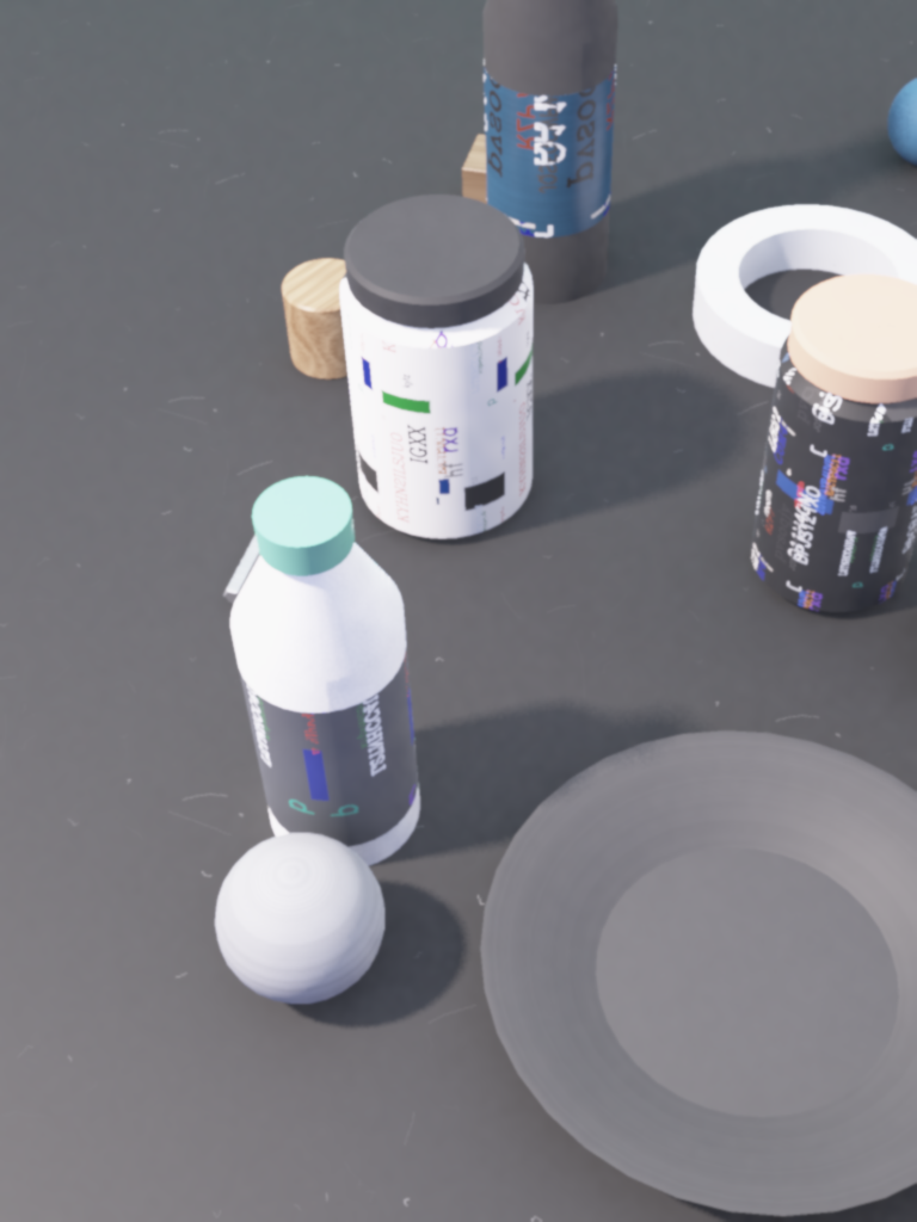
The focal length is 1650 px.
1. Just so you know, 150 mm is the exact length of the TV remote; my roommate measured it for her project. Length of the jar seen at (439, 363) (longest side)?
142 mm.
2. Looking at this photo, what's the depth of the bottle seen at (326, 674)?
518 mm.
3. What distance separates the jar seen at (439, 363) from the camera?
Approximately 629 mm.
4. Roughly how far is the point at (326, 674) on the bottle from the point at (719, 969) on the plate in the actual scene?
~173 mm
